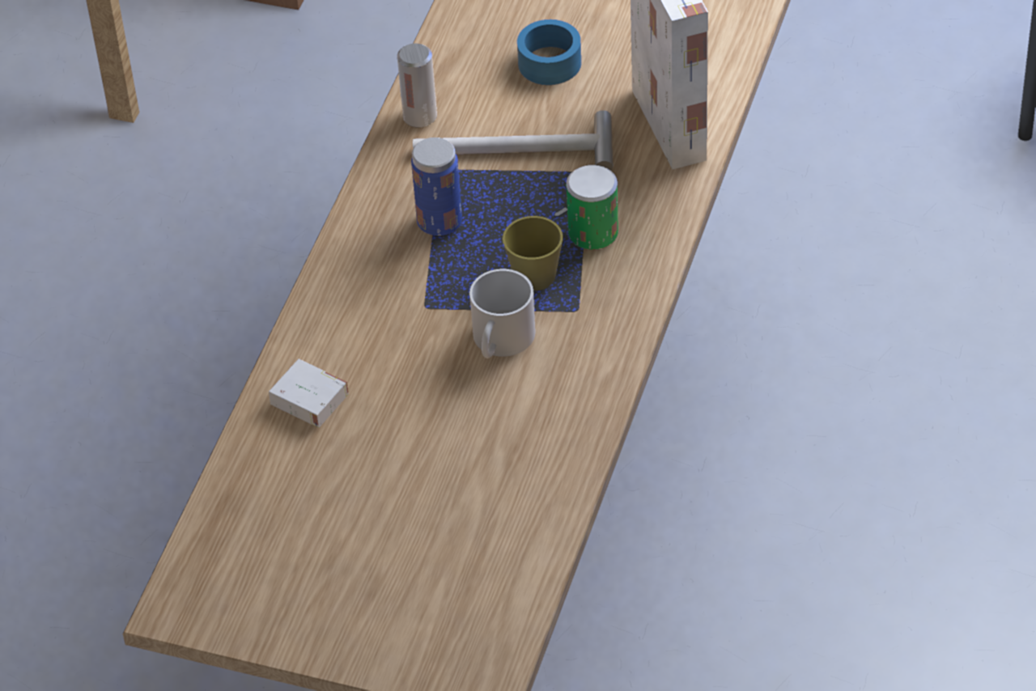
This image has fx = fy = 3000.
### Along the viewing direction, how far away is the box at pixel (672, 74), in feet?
14.4

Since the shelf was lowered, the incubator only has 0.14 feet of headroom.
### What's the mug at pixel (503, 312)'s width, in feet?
0.3

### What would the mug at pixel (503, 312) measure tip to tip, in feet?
0.4

